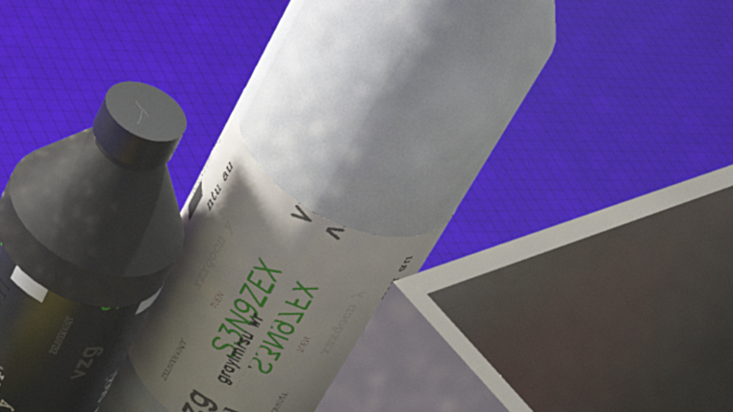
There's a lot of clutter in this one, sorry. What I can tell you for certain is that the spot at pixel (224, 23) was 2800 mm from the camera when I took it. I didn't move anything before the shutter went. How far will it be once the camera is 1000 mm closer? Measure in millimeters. 1800 mm.
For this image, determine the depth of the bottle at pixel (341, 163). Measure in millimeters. About 1025 mm.
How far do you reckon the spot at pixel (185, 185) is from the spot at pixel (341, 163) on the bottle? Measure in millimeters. About 1544 mm.
